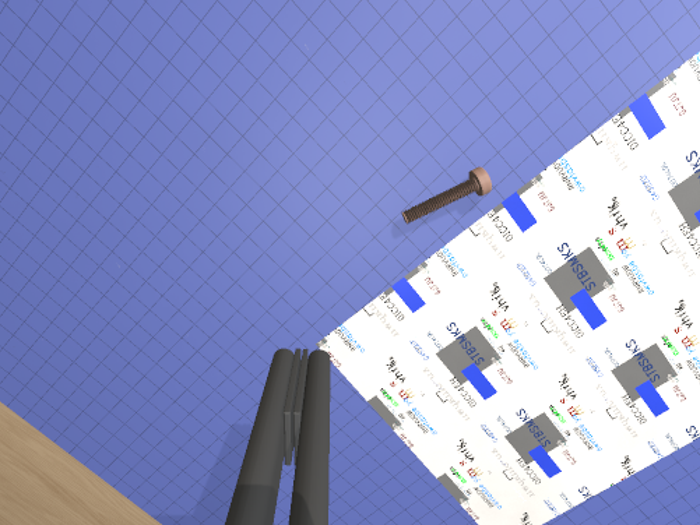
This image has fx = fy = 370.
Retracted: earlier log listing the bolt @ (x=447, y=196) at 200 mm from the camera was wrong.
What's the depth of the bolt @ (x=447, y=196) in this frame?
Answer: 210 mm
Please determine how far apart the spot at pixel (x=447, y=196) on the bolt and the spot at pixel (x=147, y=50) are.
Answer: 180 mm
